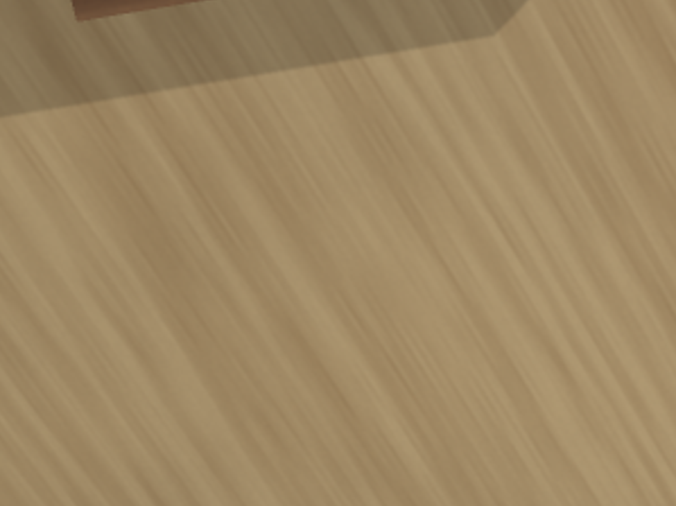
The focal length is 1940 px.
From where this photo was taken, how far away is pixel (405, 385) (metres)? 0.238 m
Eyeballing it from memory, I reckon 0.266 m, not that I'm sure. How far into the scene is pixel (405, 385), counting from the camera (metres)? 0.238 m
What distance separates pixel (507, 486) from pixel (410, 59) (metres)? 0.059 m
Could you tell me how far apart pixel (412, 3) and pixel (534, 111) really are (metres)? 0.019 m
